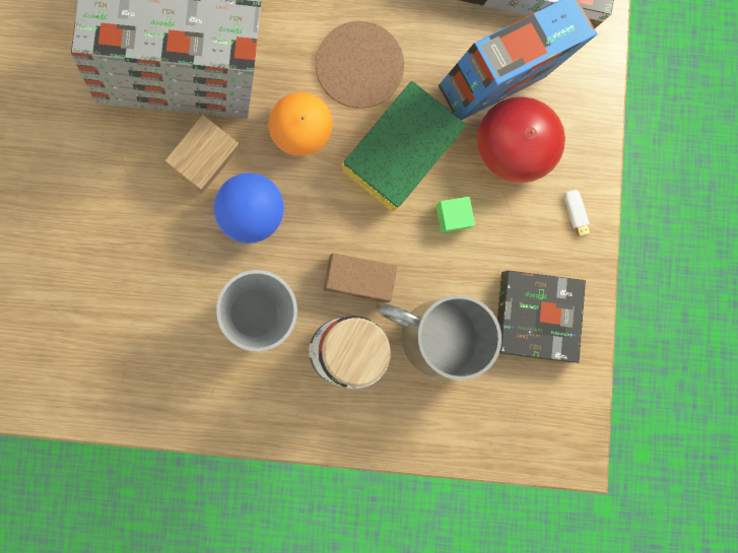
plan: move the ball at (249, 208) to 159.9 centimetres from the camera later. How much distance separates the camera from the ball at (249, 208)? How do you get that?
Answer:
True size ≈ 6.4 cm
Endpoints: (214, 208), (283, 208)
Size in pixels = 283 - 214 = 69 px
Focal length ≈ 1250 px
Depth = focal length × true size / size in pixels = 1250 × 6.4 / 69 = 115.9 cm
